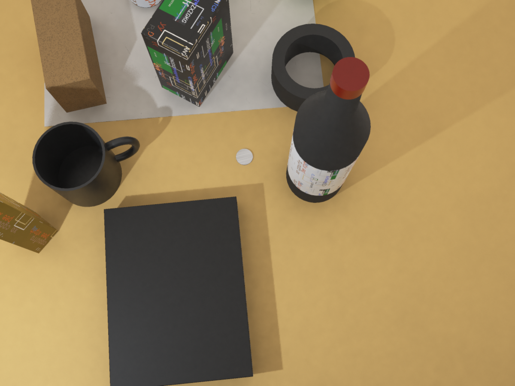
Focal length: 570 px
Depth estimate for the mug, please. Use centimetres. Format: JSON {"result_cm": 75.4}
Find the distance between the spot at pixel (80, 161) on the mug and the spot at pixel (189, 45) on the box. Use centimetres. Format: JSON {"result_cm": 23.3}
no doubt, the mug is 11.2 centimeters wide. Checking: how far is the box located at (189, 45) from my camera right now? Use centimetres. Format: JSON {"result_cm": 63.3}
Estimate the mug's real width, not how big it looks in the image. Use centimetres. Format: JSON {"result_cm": 11.2}
